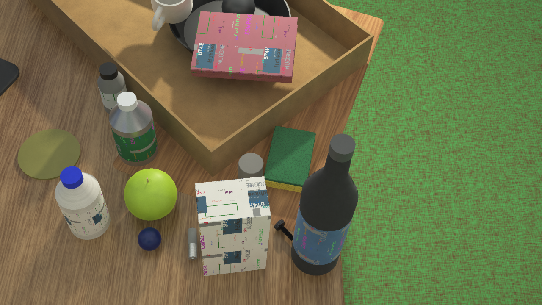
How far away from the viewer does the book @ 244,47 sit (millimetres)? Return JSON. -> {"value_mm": 1101}
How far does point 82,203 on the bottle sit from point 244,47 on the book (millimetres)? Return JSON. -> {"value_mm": 414}
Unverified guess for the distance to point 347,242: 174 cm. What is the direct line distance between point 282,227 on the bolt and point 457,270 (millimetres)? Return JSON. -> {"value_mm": 1056}
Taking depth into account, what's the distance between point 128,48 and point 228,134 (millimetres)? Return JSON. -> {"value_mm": 286}
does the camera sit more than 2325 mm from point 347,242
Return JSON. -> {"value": false}
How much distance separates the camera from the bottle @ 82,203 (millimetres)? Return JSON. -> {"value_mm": 877}
